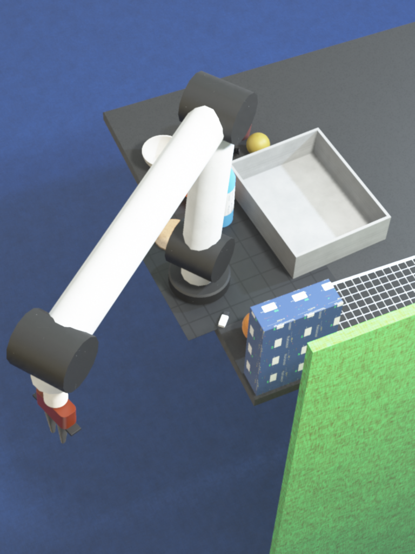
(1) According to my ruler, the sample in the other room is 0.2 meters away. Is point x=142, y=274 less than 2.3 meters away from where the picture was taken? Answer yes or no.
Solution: no
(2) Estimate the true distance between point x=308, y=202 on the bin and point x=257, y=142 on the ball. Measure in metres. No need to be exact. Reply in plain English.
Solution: Somewhere around 0.2 meters.
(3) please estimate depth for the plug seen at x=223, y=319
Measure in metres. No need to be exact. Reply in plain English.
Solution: Looks like 2.3 meters.
